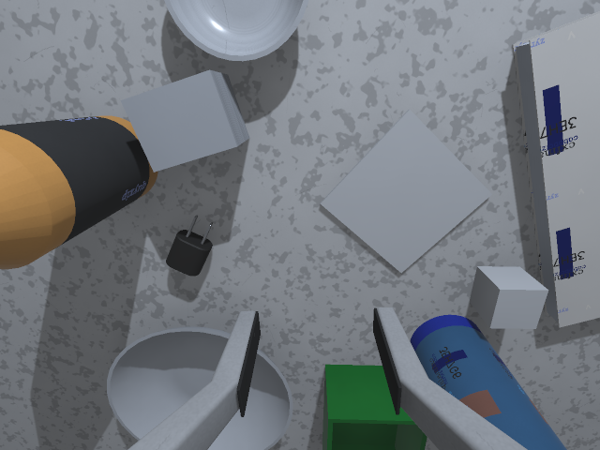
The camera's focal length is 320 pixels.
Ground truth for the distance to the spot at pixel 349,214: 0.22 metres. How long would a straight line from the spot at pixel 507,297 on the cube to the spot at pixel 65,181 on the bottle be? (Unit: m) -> 0.251 m
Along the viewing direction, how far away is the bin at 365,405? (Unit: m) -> 0.237 m
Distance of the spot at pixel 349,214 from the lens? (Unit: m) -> 0.22 m
